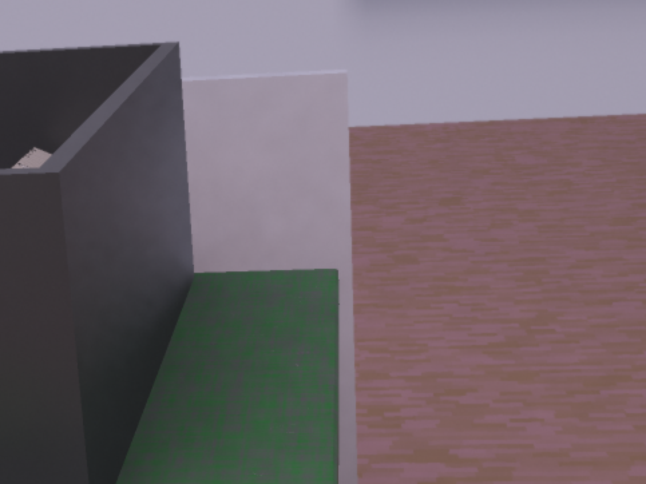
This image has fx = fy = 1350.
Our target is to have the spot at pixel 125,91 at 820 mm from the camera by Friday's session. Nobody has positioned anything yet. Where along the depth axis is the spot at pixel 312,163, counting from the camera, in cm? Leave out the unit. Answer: 121.2
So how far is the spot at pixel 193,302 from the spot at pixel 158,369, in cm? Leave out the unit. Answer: 12.9
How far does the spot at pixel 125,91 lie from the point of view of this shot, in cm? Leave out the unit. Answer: 73.9
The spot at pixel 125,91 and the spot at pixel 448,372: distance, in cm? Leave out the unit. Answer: 207.2
